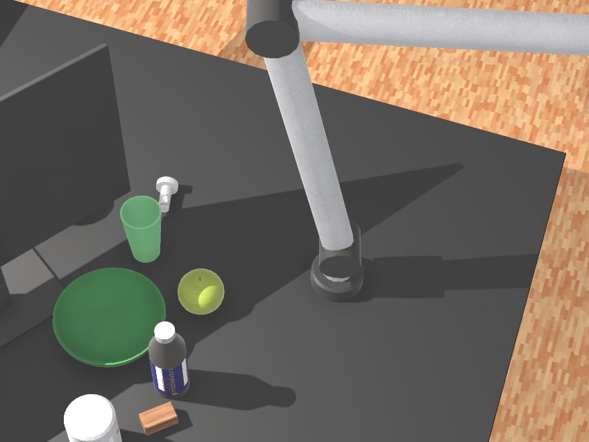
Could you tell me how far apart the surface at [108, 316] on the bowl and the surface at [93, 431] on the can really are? 27 centimetres
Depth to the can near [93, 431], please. 166 centimetres
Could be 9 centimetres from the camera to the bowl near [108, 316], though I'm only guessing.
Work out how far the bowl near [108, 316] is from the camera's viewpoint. 189 centimetres
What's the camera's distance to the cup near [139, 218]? 193 centimetres
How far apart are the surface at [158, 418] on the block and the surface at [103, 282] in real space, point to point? 26 centimetres
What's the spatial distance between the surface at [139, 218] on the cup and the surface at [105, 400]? 36 centimetres
